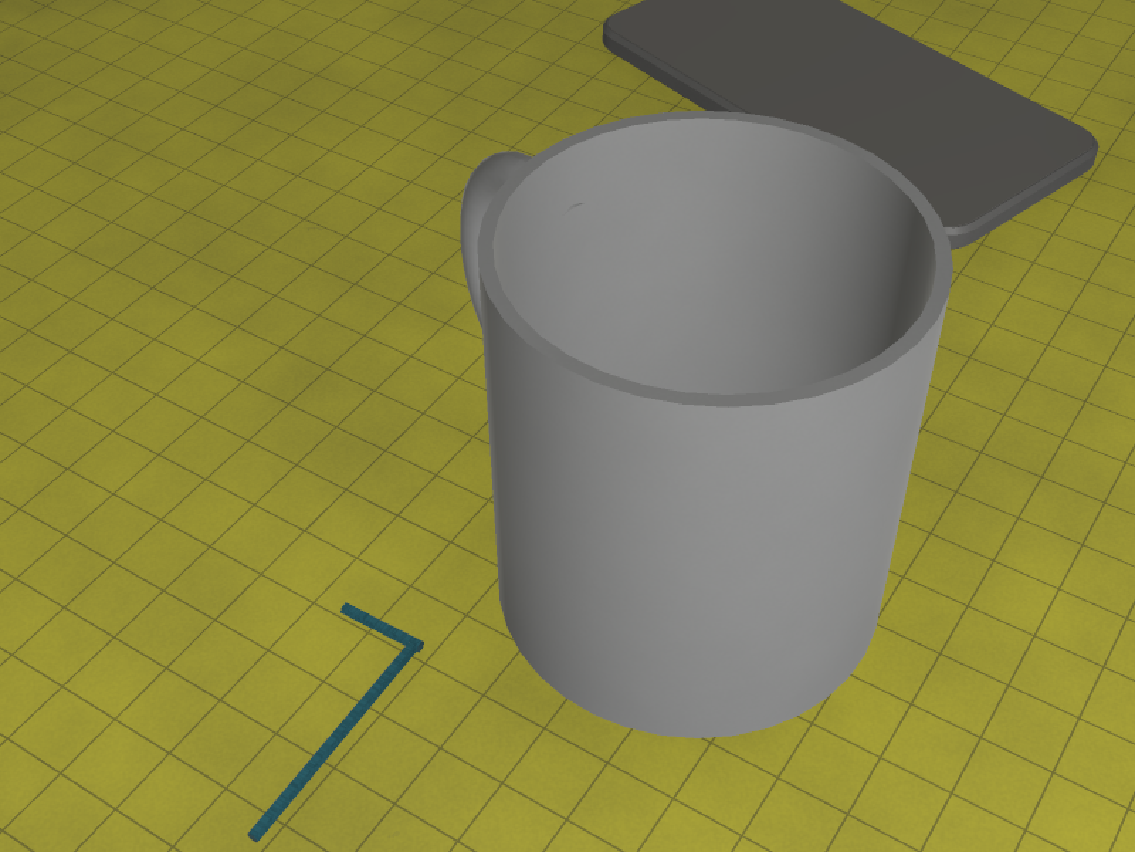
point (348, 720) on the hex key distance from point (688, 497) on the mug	10 cm.
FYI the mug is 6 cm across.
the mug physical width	6 cm.
